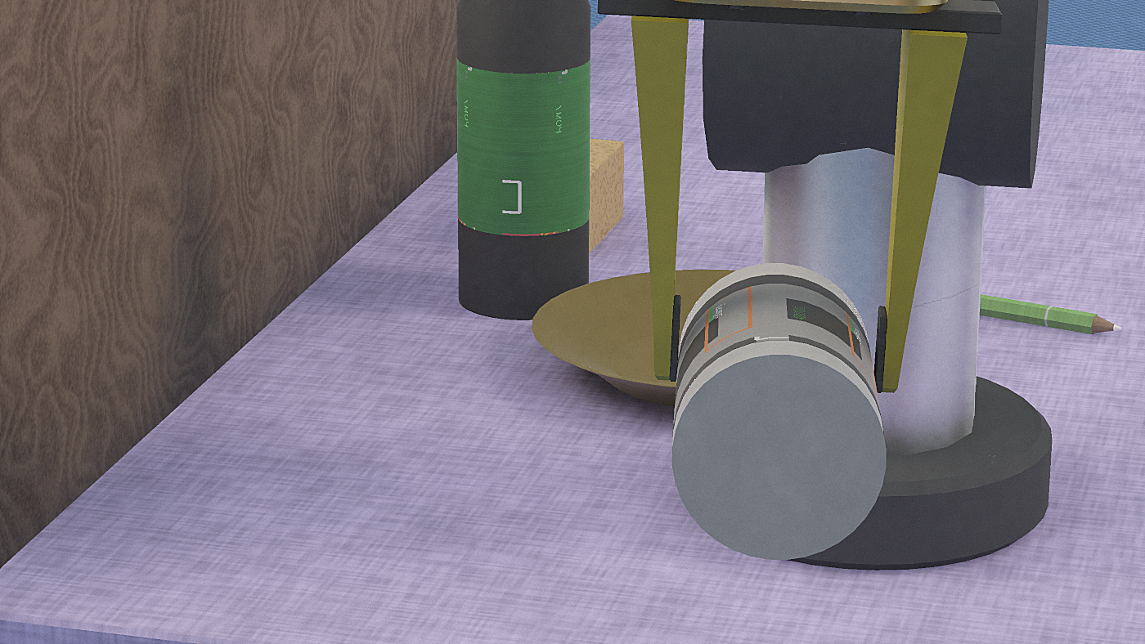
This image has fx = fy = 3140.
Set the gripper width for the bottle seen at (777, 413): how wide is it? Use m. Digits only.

0.053

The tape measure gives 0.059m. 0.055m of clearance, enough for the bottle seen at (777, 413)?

No

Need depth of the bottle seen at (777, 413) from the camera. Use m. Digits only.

0.901

